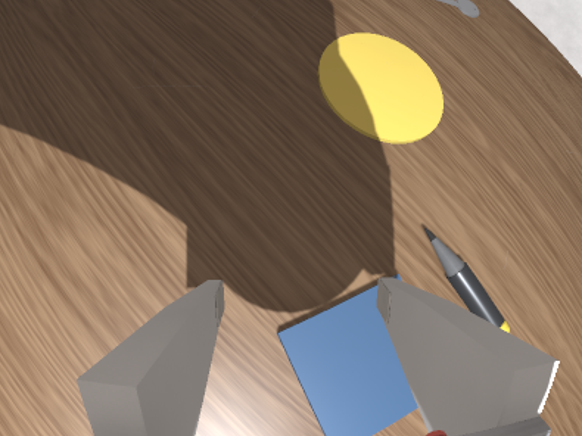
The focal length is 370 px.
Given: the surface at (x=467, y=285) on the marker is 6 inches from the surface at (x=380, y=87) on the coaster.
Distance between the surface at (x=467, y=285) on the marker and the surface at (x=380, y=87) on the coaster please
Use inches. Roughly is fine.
It's 6 inches, as stated.
